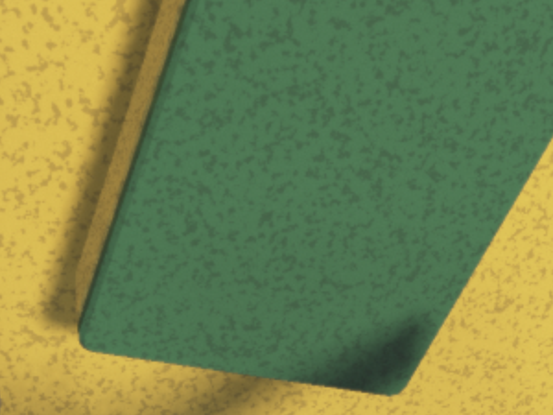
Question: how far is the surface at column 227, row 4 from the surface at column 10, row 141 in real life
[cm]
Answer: 5.4

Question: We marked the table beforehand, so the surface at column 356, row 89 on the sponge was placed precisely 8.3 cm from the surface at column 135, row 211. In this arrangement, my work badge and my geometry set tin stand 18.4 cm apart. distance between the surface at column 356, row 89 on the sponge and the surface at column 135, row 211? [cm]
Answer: 8.3

